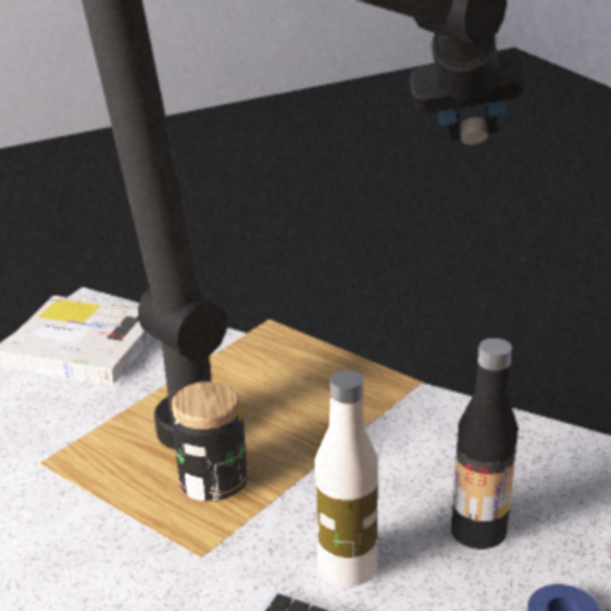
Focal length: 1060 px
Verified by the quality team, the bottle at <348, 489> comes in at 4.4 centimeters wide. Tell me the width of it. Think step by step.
Real span = 4.4 cm (given)
Answer: 4.4 cm
